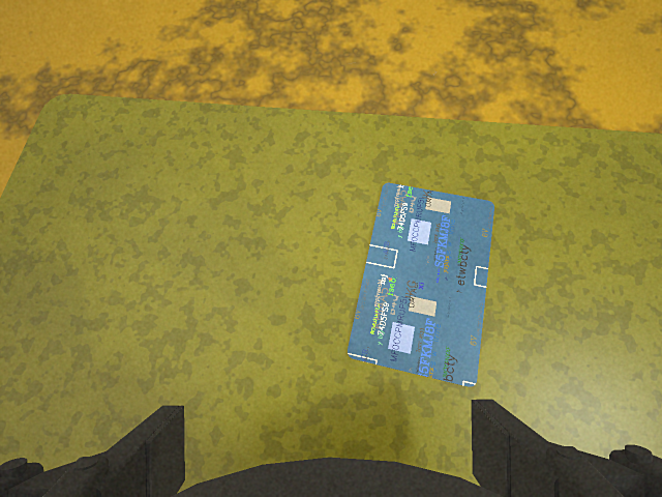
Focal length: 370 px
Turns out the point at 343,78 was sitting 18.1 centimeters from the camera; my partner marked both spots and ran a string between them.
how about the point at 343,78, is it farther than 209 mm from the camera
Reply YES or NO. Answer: NO
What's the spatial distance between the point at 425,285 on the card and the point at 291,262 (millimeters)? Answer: Roughly 53 mm
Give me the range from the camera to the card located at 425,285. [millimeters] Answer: Roughly 143 mm
